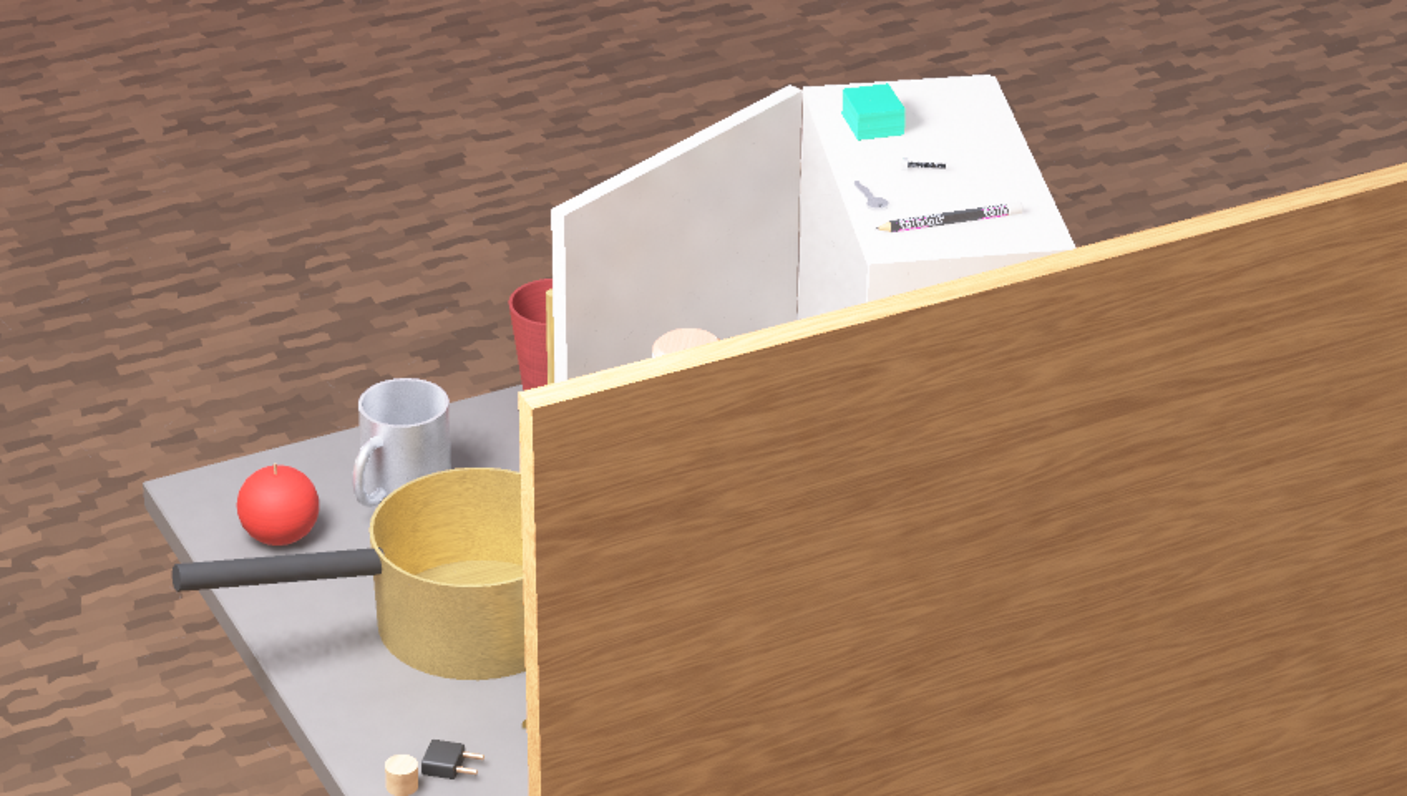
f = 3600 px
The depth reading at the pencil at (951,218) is 2.91 m.
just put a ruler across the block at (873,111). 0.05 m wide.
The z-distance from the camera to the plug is 2.56 m.
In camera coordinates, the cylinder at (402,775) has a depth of 2.54 m.
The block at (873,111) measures 0.05 m across.
